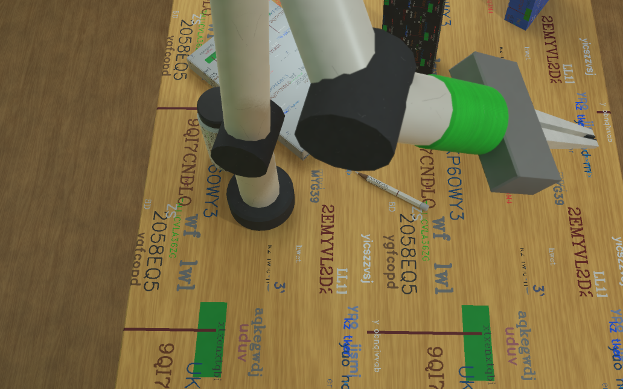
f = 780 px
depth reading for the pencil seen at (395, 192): 104 centimeters
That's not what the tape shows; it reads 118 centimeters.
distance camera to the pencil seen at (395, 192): 118 centimeters
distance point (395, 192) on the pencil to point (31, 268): 126 centimeters
